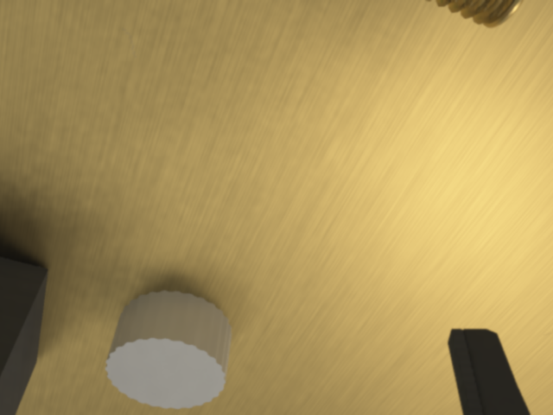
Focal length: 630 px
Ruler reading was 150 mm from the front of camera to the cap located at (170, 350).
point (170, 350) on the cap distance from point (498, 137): 87 mm
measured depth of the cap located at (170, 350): 150 mm
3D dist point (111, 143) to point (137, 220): 21 mm
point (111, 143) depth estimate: 130 mm
